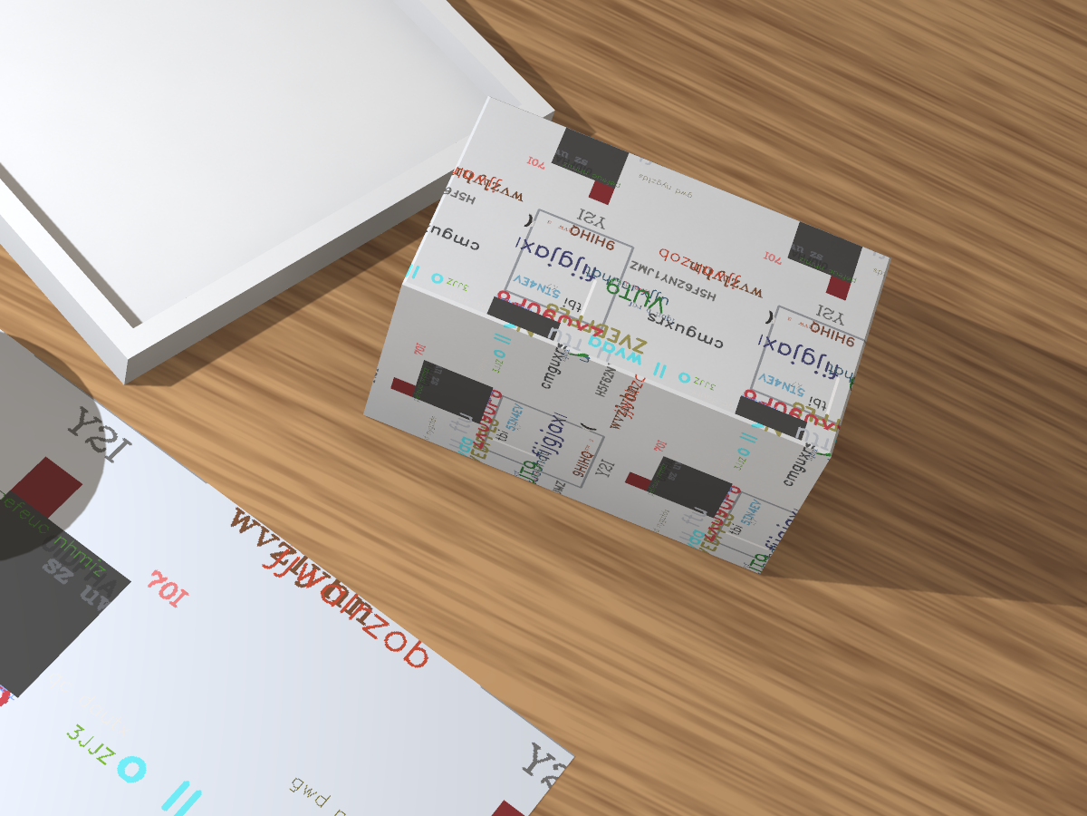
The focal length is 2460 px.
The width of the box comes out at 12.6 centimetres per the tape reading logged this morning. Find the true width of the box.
12.6 centimetres.

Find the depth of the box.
68 centimetres.

